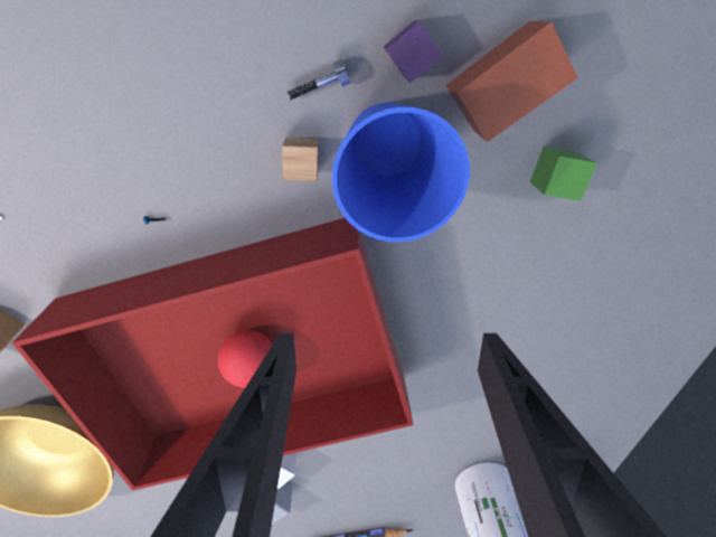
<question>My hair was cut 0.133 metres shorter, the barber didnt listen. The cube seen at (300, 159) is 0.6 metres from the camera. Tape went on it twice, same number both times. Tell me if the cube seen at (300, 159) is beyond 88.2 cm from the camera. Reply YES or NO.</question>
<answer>NO</answer>
